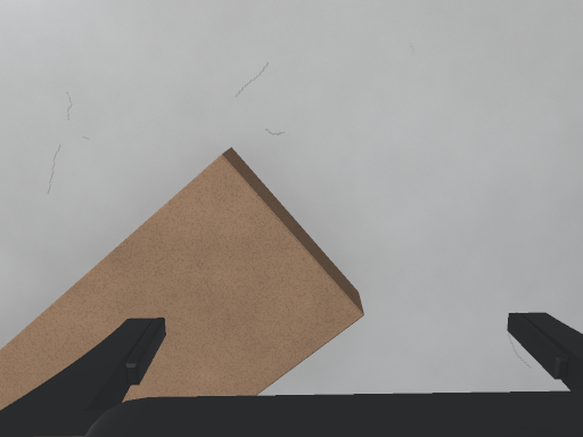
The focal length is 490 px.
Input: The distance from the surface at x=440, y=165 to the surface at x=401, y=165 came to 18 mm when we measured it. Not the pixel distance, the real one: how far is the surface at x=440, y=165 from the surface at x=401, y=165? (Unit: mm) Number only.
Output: 18
